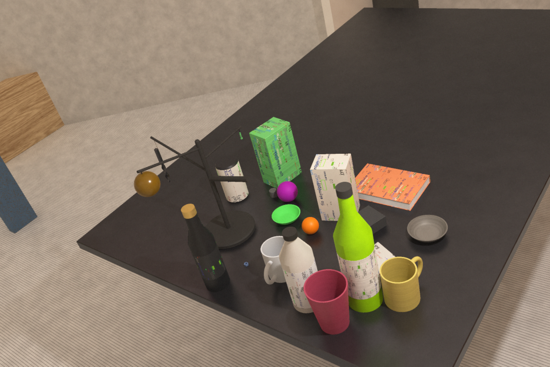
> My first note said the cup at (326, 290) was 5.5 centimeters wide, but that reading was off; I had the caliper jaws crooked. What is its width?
7.7 centimeters
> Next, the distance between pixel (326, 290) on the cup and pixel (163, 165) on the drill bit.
57.7 centimeters
